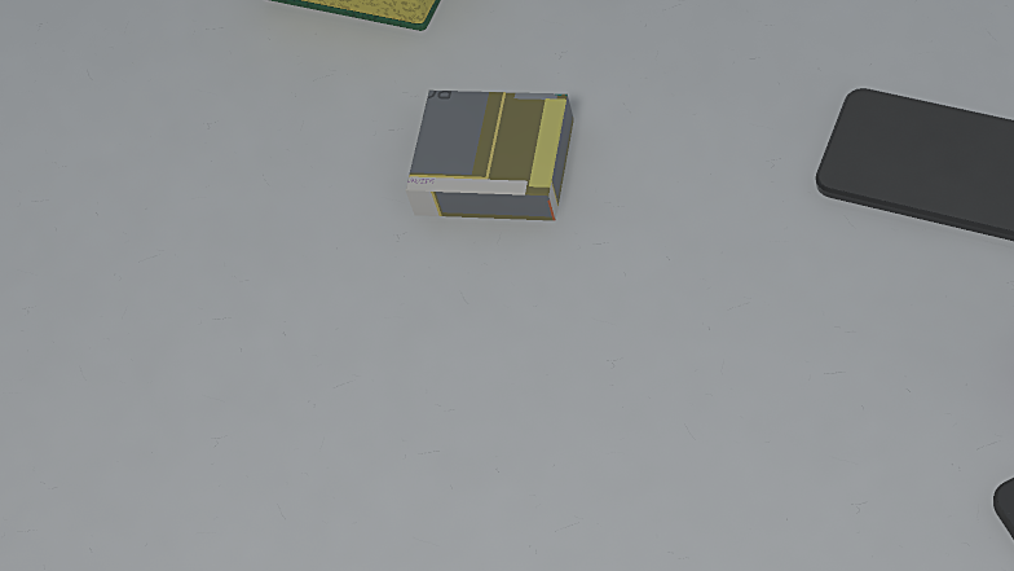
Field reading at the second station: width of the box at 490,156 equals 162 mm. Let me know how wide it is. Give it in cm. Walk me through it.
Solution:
True size = 16.2 cm (your figure)
Answer: 16.2 cm
